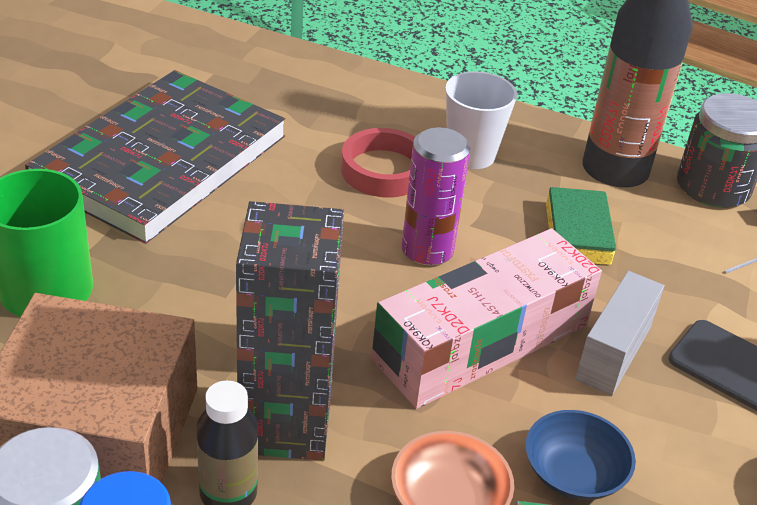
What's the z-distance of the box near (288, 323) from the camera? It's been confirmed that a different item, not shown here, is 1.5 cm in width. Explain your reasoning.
True size: about 7.2 cm
Edges: (237, 327), (334, 334)
Apparent size = sqrt((334 - 237)^2 + (334 - 327)^2) = 97 px
Focal length: about 1120 px
Distance from the camera = focal length * true size / apparent size = 1120 * 7.2 / 97 = 83.1 cm
